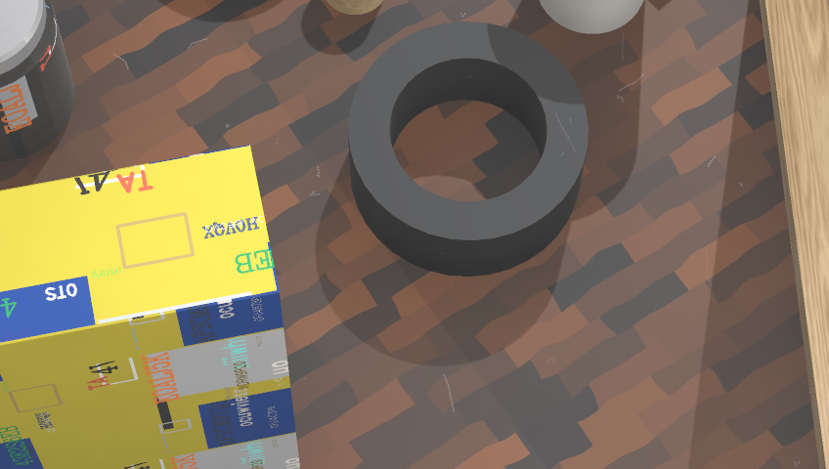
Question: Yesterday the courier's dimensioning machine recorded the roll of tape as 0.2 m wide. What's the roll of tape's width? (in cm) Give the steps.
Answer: True span: about 20.0 cm, as given
So the width is 20.0 cm.
